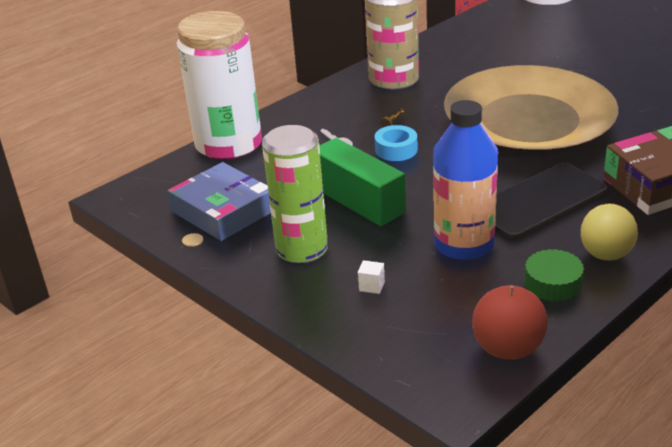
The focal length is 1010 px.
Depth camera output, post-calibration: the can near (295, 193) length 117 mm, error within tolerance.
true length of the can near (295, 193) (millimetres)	117
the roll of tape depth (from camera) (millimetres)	981
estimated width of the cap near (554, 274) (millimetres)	47
